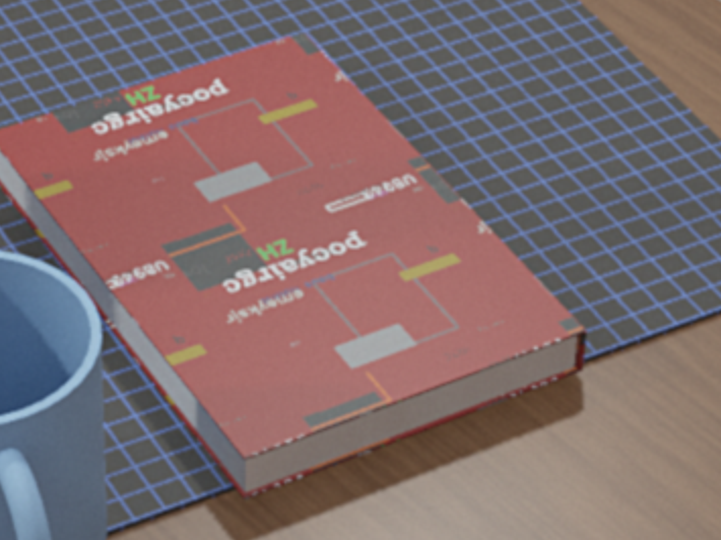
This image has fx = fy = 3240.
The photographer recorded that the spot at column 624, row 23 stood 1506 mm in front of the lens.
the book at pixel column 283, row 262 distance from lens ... 1329 mm
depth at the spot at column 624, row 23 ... 1506 mm
